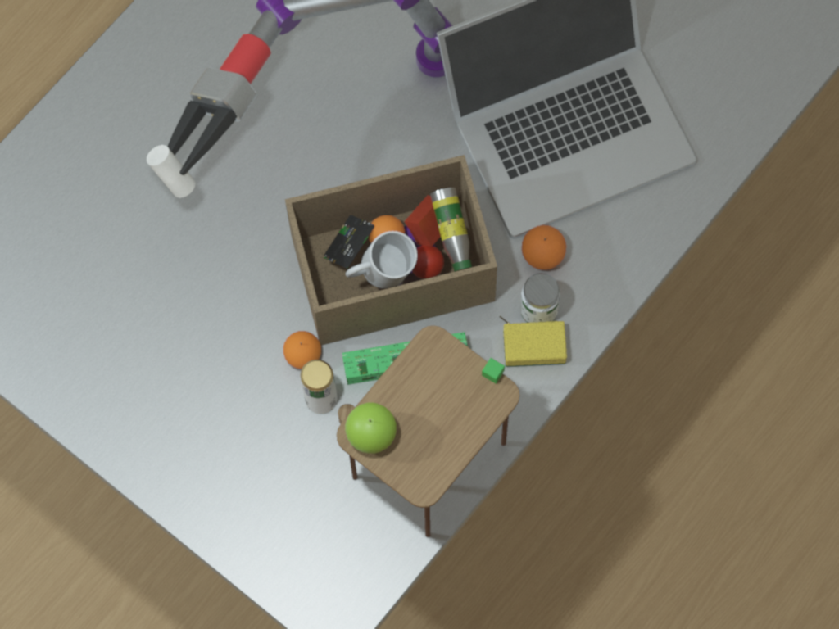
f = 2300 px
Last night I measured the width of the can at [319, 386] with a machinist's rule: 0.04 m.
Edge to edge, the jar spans 0.05 m.
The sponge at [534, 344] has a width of 0.05 m.
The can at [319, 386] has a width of 0.04 m.
